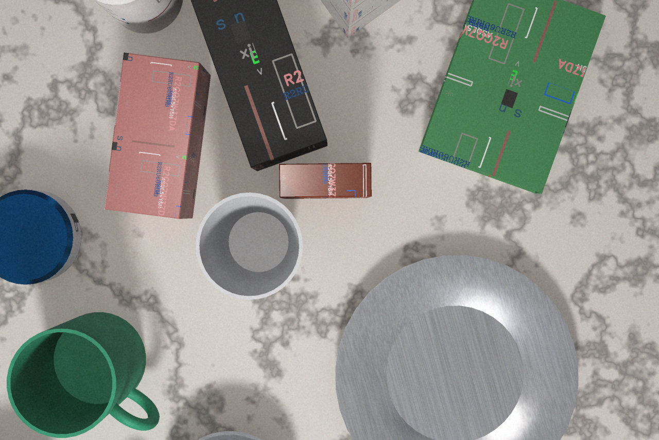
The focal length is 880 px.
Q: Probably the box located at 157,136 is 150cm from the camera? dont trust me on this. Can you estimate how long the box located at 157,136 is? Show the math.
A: Distance from the camera ≈ 74.4 cm
Opposite edges: (148, 214), (168, 58)
Span in the image = √((168 - 148)² + (214 - 58)²) = 157 px
True span = distance from the camera · span in the image / focal length = 74.4 · 157 / 880 = 13.3 cm
